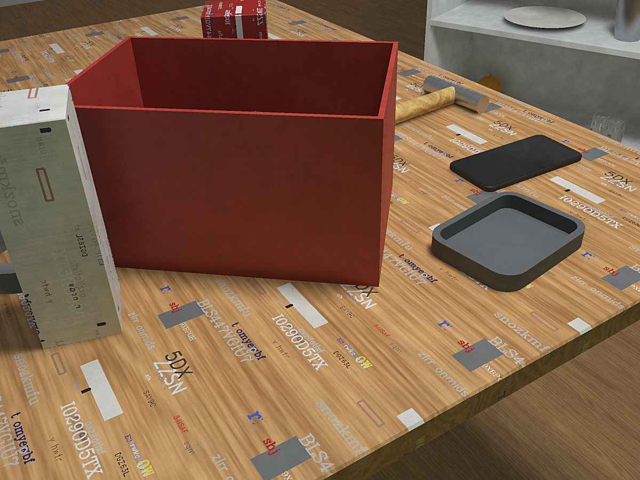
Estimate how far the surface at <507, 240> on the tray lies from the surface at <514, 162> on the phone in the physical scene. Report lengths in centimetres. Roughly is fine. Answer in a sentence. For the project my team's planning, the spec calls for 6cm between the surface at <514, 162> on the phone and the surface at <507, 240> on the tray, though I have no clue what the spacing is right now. Between the surface at <514, 162> on the phone and the surface at <507, 240> on the tray, the distance is 17cm.
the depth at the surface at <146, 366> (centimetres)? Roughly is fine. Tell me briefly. The surface at <146, 366> sits 53cm from the camera.
